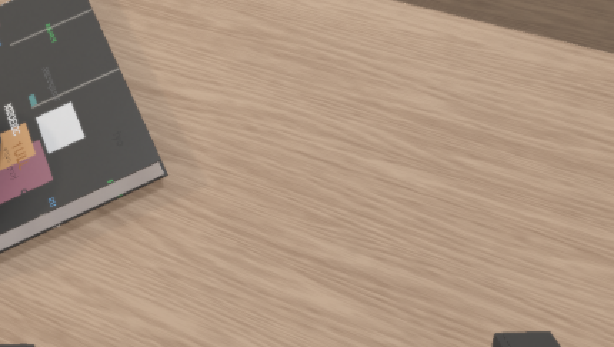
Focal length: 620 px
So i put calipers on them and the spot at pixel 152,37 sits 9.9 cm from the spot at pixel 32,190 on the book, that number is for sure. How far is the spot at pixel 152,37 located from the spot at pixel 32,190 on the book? 9.9 cm
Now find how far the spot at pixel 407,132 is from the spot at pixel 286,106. 5.4 cm
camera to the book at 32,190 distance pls 25 cm
